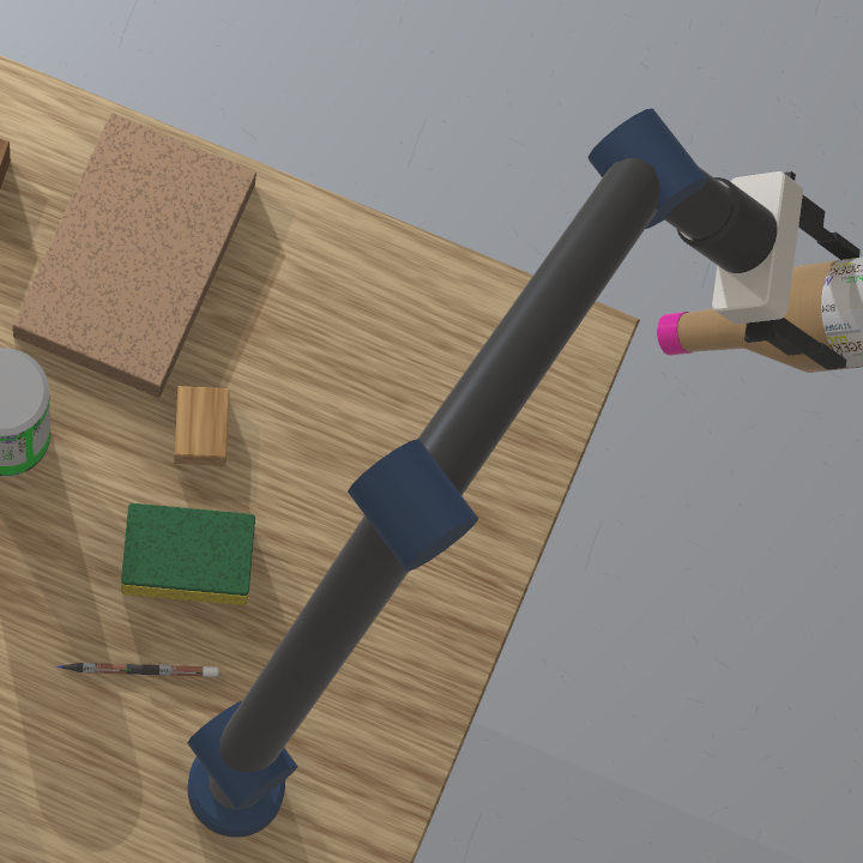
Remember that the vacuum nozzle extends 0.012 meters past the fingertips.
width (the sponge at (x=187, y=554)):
0.09 meters
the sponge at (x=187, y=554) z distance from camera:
2.98 meters
